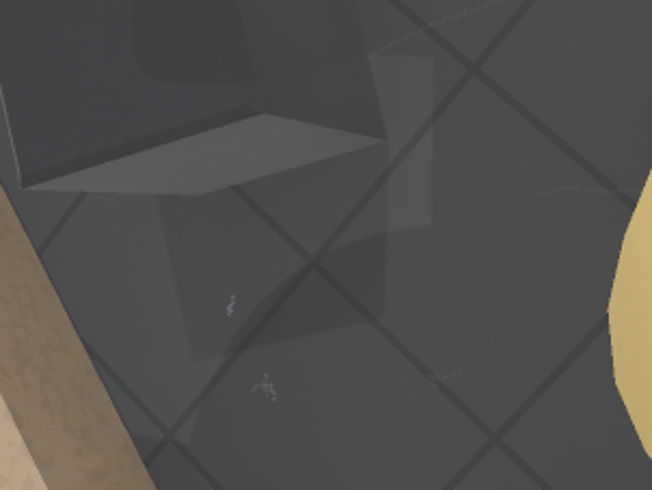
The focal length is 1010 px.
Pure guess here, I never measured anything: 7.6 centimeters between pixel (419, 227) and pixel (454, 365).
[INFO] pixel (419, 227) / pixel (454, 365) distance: 1.9 centimeters
